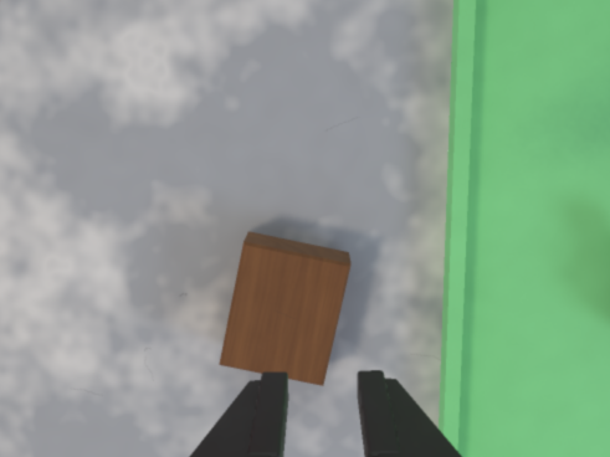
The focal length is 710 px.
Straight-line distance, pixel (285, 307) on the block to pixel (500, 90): 11 cm.
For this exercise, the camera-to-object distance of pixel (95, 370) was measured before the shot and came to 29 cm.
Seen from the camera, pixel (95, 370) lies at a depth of 29 cm.
